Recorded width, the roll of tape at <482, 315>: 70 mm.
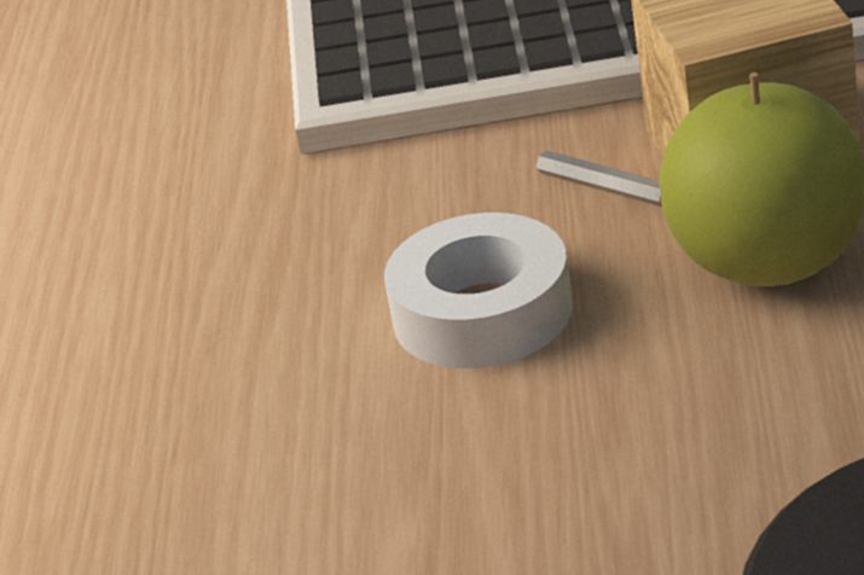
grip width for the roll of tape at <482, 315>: 70 mm
